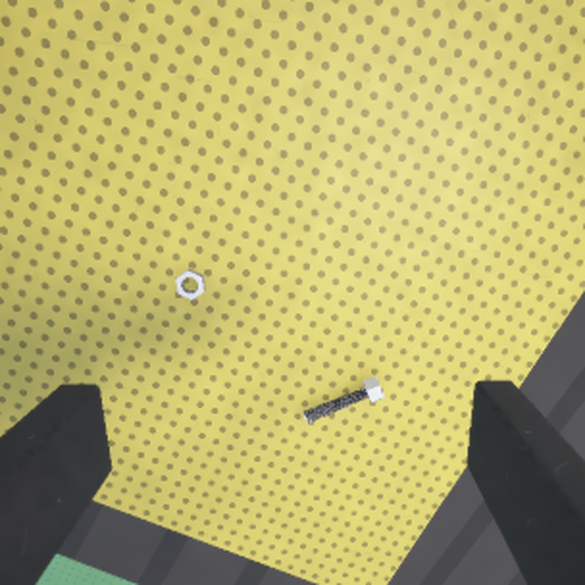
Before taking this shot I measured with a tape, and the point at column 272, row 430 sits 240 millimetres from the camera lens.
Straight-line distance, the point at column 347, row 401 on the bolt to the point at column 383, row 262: 62 millimetres.
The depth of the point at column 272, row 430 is 240 millimetres.
